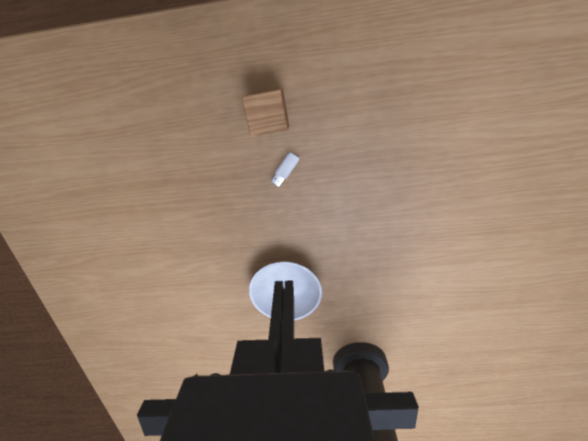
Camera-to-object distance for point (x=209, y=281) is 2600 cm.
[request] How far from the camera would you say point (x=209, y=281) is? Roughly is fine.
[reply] Roughly 45 cm. The 2600 cm figure must have the wrong number or unit.
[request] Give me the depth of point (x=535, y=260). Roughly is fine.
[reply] 41 cm
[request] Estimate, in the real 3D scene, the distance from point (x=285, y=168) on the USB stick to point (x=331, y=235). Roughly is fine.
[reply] 11 cm
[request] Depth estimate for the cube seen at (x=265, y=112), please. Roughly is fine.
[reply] 31 cm
